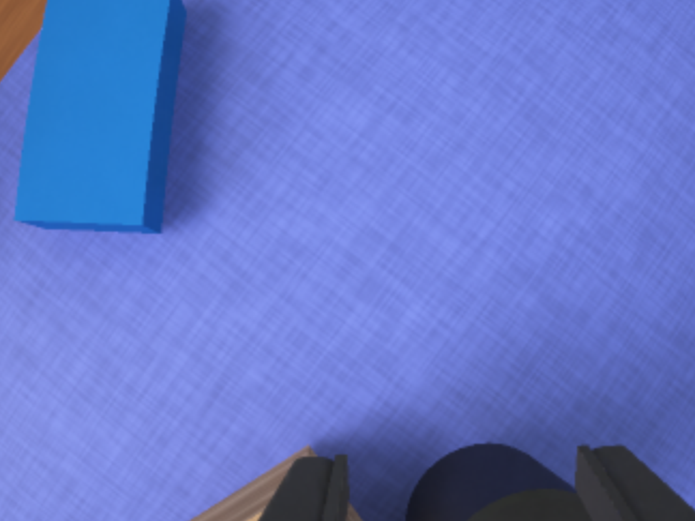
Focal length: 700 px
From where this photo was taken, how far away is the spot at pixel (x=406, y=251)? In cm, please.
18.2cm

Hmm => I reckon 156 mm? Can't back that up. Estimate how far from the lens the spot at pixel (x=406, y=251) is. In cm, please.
18.2cm

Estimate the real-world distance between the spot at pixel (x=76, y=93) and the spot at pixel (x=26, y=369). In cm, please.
7.5cm

